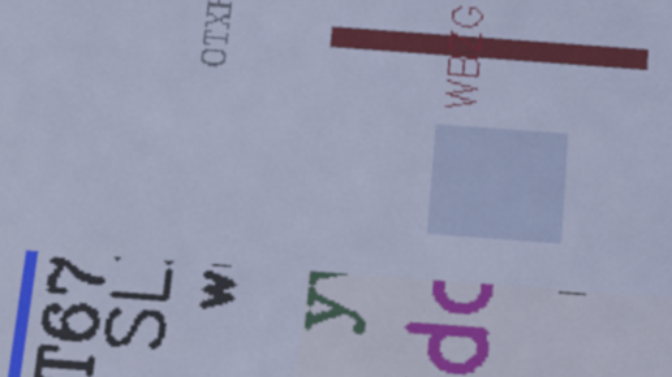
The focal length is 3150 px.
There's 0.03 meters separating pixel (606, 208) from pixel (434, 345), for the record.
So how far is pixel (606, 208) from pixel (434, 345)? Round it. 0.03 meters
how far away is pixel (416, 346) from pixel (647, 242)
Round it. about 0.03 meters
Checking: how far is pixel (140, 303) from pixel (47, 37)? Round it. about 0.04 meters
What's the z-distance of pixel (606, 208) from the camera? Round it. about 0.41 meters
